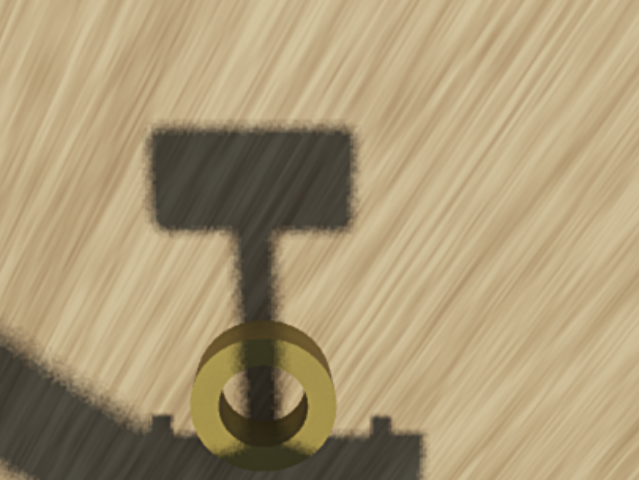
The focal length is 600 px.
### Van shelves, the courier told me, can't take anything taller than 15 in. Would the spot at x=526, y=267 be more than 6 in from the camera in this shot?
Yes.

